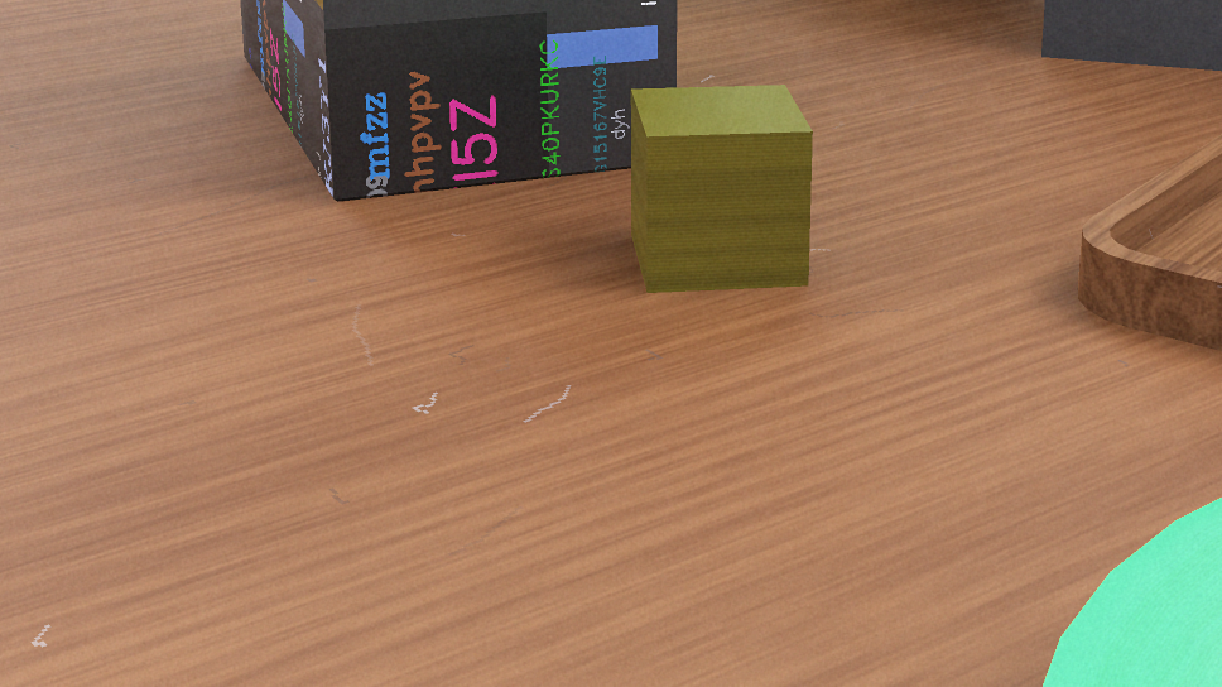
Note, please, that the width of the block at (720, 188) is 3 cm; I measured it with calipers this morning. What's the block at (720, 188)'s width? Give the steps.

True span = 3.0 cm (from the question)
No estimate is needed, so the answer is 3.0 cm.
